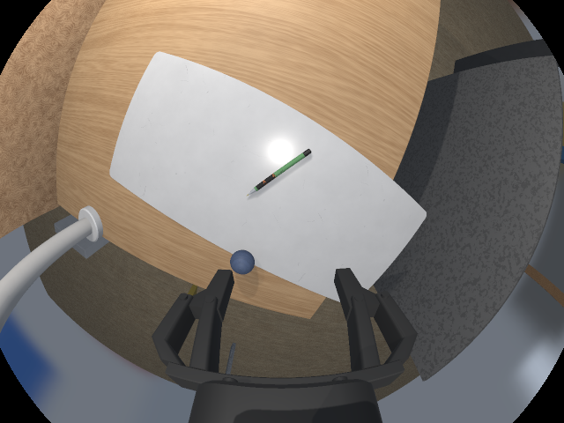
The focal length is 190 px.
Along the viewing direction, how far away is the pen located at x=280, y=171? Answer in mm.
285
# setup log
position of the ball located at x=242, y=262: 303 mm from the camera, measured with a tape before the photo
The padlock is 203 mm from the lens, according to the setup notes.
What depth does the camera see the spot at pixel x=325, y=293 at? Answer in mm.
376
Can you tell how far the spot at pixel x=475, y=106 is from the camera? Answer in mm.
345
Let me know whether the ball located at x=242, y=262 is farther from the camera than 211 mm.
yep
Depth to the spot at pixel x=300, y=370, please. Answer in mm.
1881
